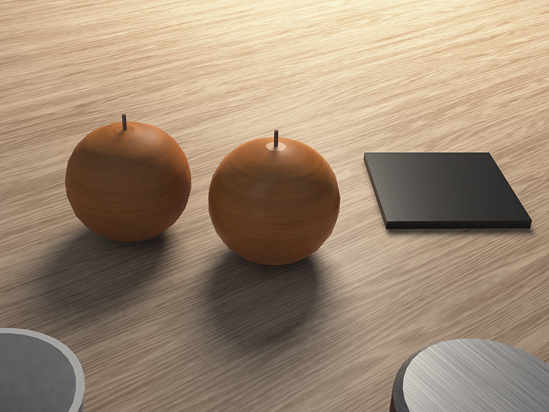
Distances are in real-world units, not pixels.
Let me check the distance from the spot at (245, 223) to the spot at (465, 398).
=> 16.1 cm
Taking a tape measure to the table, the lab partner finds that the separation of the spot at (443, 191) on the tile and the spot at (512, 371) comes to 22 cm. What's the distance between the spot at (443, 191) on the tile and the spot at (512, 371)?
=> 22 cm
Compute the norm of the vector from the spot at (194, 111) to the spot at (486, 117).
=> 26.3 cm
